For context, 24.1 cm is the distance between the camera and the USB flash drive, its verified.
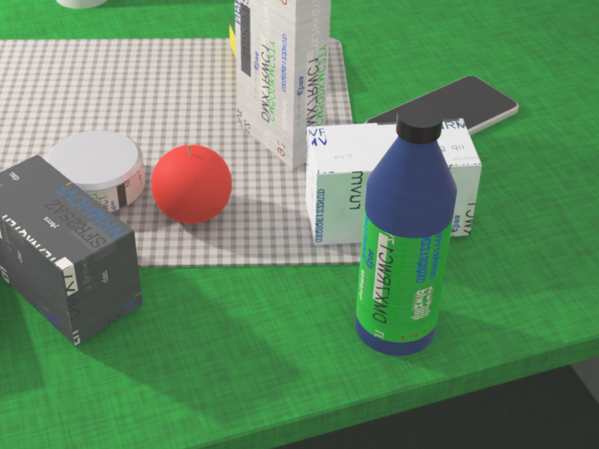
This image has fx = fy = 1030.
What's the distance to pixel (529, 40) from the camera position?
around 113 cm
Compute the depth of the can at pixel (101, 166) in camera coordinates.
around 88.6 cm
